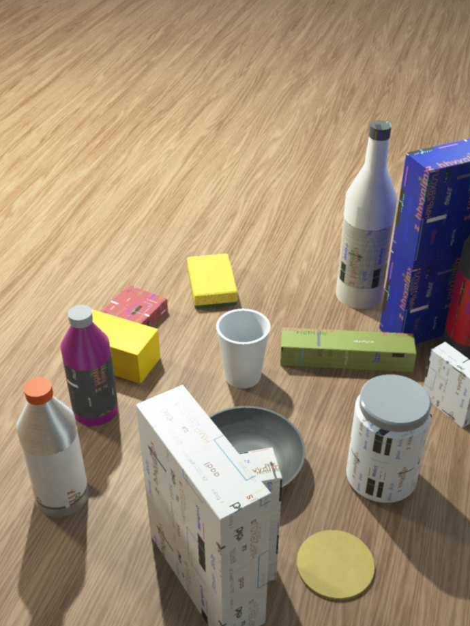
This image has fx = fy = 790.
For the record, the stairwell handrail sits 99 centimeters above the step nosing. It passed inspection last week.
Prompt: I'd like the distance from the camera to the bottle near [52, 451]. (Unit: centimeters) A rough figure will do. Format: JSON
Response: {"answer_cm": 88}

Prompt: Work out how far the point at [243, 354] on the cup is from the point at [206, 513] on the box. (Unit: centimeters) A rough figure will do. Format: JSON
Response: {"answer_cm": 38}

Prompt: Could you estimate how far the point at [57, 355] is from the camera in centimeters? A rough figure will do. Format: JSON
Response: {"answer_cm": 118}

